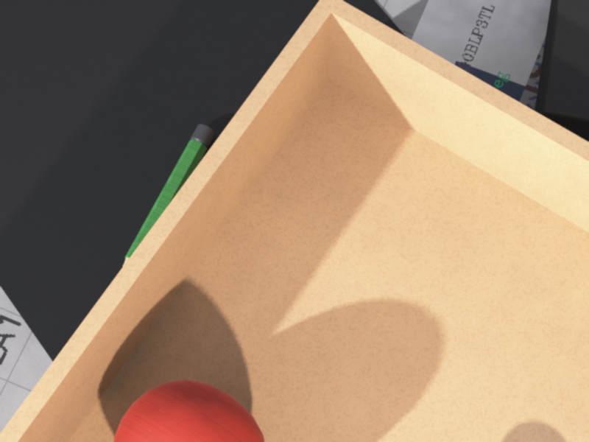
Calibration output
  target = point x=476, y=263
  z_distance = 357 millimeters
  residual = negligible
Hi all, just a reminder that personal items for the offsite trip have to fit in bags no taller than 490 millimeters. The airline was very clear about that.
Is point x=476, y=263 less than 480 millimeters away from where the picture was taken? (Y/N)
Y

